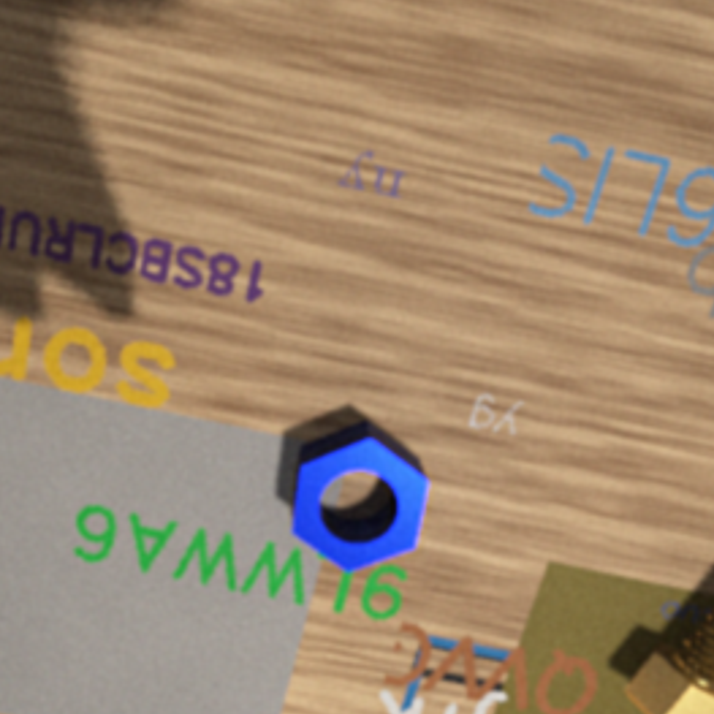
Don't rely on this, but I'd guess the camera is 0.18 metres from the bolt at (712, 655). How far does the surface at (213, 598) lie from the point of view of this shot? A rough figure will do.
Around 0.23 metres.
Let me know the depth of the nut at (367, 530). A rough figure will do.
Around 0.22 metres.
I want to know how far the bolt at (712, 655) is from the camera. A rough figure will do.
Around 0.22 metres.
